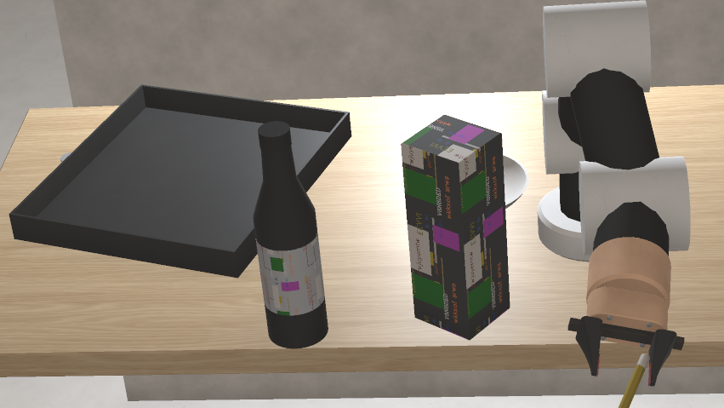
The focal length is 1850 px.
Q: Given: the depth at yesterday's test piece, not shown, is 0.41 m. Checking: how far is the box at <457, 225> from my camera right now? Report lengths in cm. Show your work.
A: Real span: about 21.6 cm
Edge pixels: (450, 116), (460, 336)
Apparent span = sqrt((460 - 450)^2 + (336 - 116)^2) = 220 px
Distance from the camera = focal length * real span / apparent span = 1850 * 21.6 / 220 = 181.6 cm
